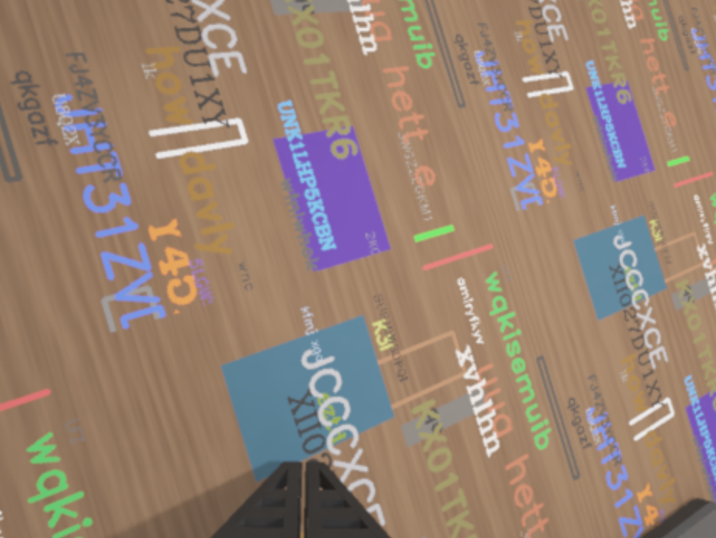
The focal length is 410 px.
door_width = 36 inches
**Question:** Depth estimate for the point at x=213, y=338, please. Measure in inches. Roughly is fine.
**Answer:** 5

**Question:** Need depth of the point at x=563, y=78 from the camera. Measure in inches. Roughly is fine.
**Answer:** 8

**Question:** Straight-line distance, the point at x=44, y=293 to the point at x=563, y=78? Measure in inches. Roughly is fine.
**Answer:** 9

